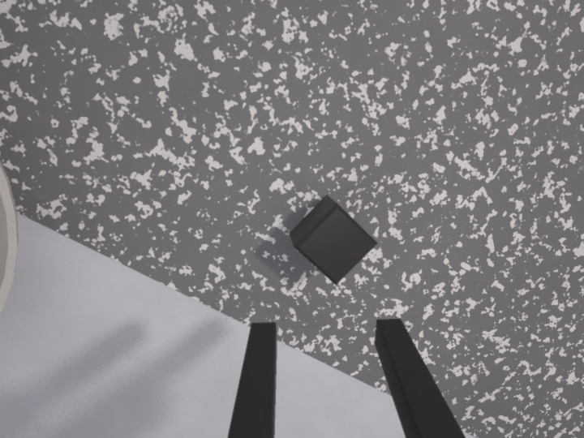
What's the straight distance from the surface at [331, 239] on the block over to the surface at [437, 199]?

Around 62 millimeters

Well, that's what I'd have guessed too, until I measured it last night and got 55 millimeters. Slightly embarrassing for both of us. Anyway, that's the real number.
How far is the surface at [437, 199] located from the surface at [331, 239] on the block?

55 millimeters

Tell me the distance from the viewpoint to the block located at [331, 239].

Around 135 millimeters

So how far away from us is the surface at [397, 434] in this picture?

Around 183 millimeters

